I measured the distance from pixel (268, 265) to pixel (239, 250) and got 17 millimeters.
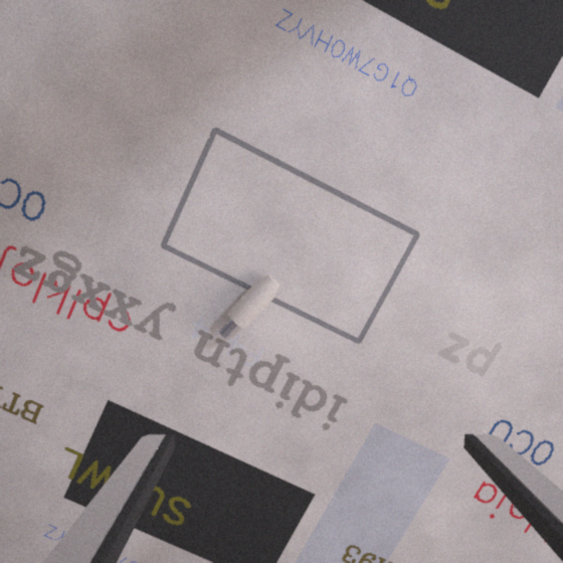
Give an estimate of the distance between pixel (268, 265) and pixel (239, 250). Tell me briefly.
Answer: No need to estimate: it's 17 millimeters.
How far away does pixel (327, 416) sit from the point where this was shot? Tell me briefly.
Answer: It's 191 millimeters away.
